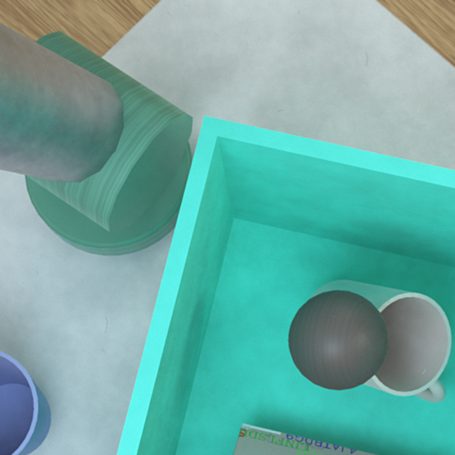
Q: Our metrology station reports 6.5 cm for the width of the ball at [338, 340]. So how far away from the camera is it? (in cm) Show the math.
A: True size ≈ 6.5 cm, as given
Edges: (288, 340), (387, 340)
Size in the image = 387 - 288 = 99 px
Focal length ≈ 1100 px
Depth = focal length · true size / size in the image = 1100 · 6.5 / 99 = 72.2 cm
